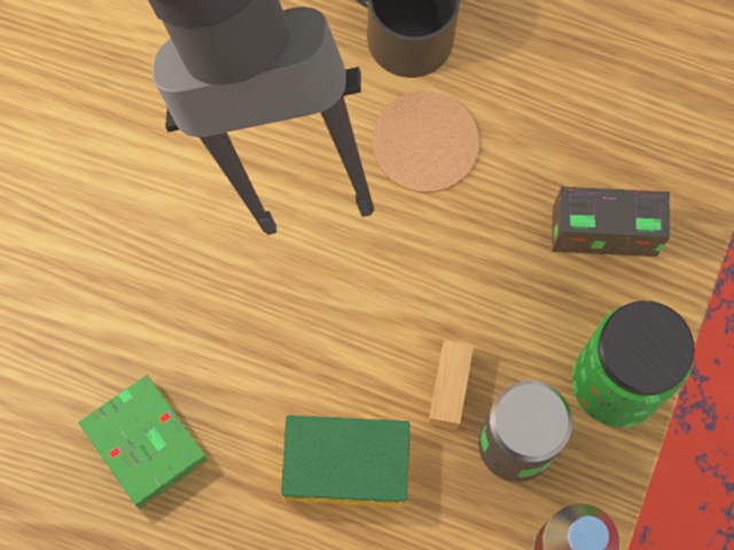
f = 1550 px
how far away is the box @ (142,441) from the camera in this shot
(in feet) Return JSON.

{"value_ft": 4.3}

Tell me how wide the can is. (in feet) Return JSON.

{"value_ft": 0.2}

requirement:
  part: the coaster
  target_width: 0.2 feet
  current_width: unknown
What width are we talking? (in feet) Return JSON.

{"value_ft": 0.3}

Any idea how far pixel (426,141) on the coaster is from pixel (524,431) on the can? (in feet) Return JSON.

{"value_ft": 1}

